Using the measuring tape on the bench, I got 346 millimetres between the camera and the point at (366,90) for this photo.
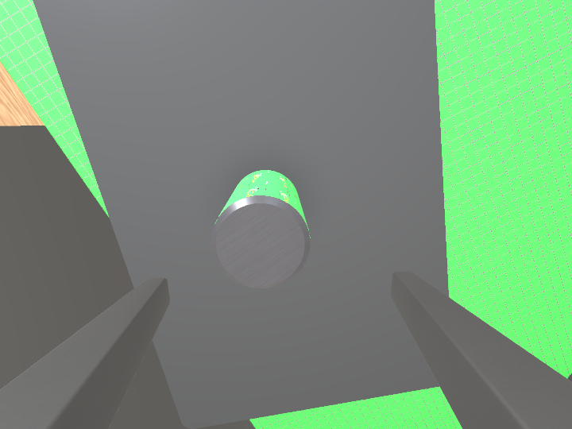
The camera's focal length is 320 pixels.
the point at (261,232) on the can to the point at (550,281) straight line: 411 millimetres.
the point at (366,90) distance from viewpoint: 346 millimetres.
